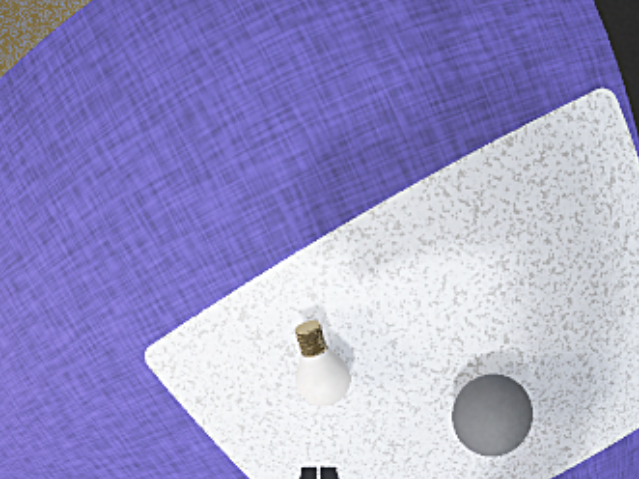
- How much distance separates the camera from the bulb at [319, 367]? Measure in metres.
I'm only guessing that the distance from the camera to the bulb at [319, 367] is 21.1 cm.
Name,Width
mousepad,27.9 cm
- 0.255 m
